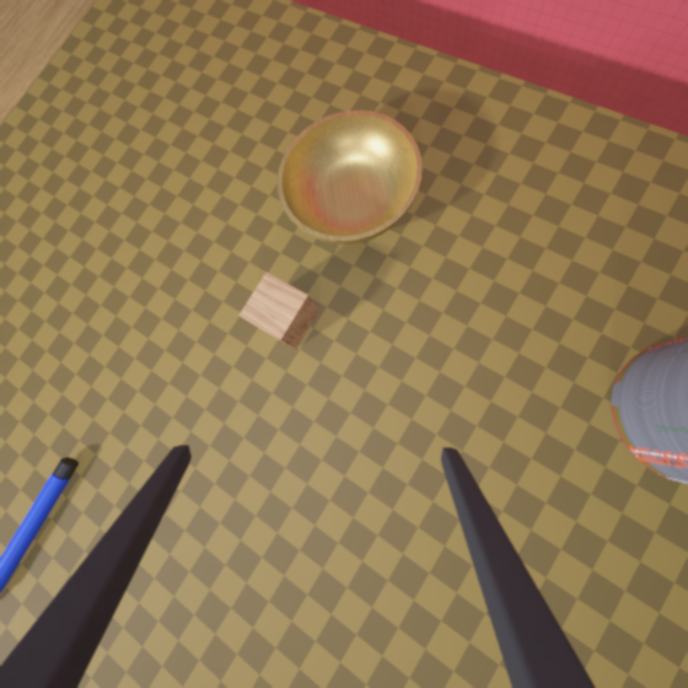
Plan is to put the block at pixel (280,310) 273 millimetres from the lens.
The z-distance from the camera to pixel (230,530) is 219 millimetres.
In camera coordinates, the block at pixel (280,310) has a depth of 209 millimetres.
